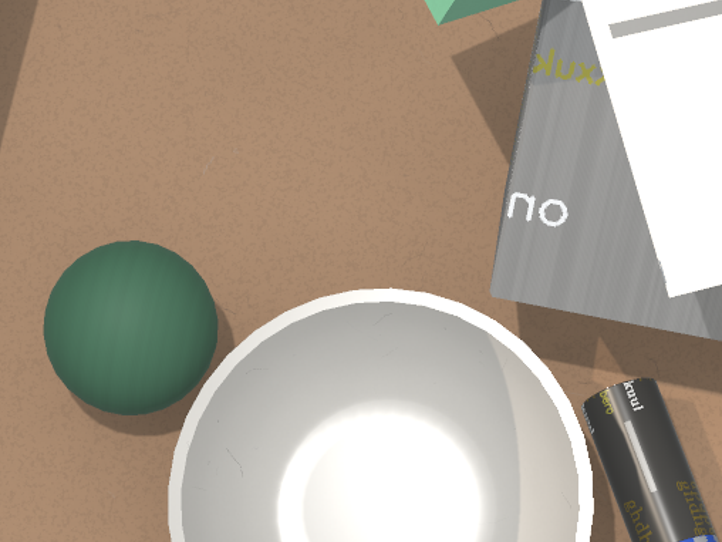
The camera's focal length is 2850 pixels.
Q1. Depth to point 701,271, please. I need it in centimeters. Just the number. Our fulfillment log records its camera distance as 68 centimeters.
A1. 68

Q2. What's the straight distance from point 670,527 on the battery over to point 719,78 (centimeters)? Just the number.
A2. 16.8

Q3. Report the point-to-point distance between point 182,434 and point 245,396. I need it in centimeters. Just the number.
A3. 2.2

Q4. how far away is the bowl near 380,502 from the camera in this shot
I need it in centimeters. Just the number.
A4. 82.1

